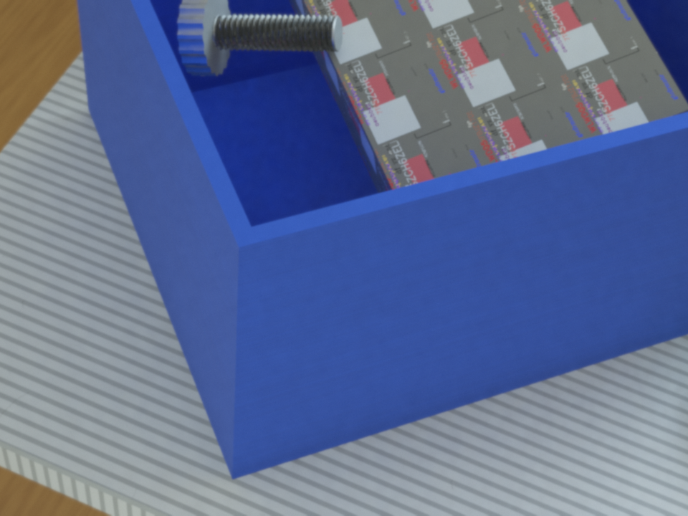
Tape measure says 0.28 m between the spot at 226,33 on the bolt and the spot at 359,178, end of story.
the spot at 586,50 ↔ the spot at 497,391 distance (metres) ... 0.3
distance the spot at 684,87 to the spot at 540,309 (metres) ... 0.381
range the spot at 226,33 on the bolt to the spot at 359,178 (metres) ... 0.28
